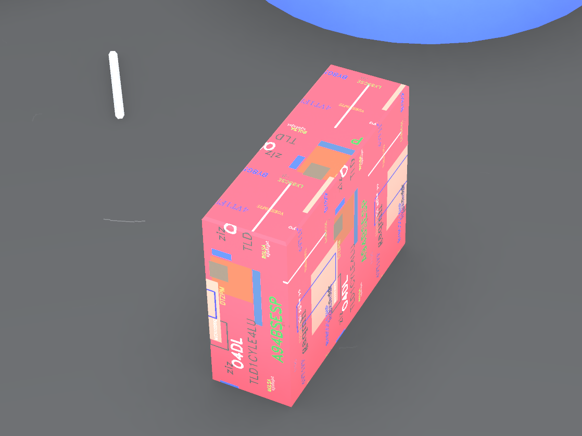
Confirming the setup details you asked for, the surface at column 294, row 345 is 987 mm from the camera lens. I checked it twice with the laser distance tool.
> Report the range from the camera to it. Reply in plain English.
The distance between the lens and the surface at column 294, row 345 is 987 mm.
